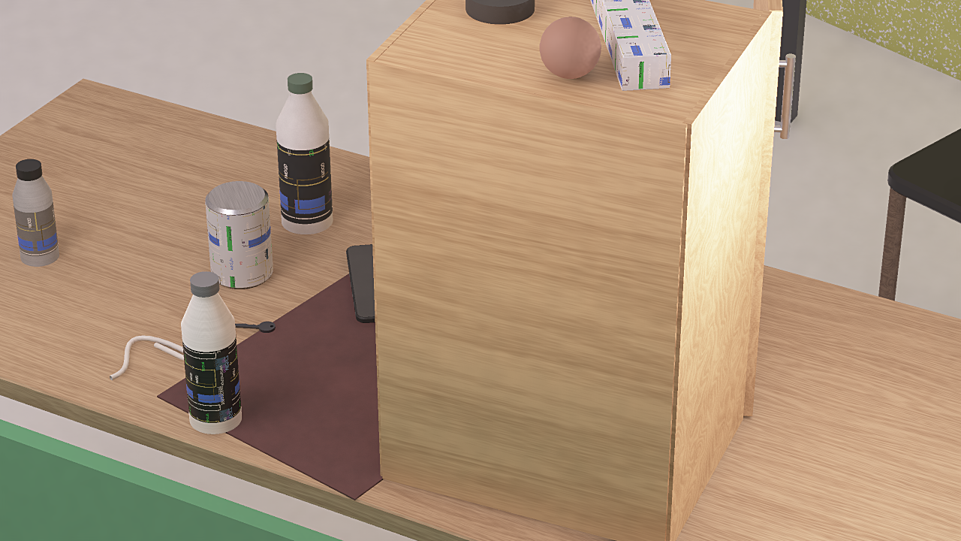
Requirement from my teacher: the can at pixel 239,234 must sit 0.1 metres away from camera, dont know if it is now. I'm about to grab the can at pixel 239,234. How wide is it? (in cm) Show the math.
Depth ≈ 269.7 cm
Endpoints: (208, 237), (271, 232)
Span in the image = √((271 - 208)² + (237 - 232)²) = 63 px
Focal length ≈ 2300 px
Actual span = depth · span in the image / focal length = 269.7 · 63 / 2300 = 7.4 cm
